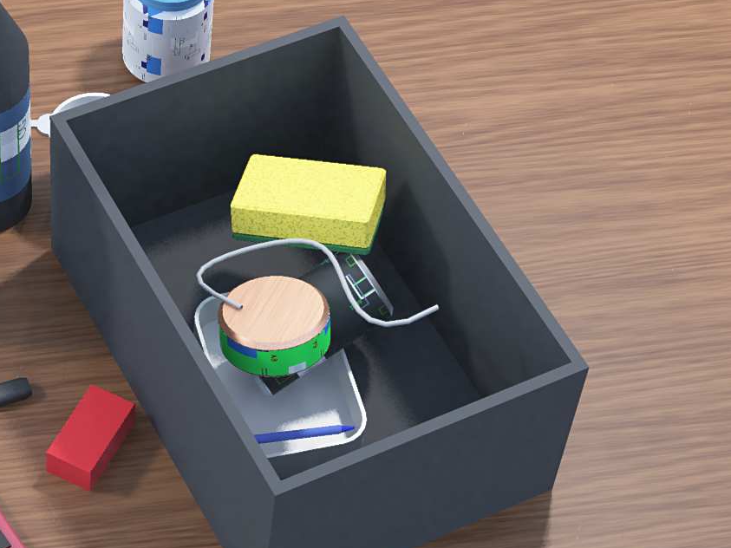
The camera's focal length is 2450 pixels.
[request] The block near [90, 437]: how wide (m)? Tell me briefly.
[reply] The width across the block near [90, 437] works out to 0.04 metres.
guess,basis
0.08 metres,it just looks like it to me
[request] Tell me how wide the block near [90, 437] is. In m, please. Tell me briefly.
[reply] The width of the block near [90, 437] is 0.04 metres.
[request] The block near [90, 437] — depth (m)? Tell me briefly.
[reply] The block near [90, 437] is at a depth of 1.9 metres.
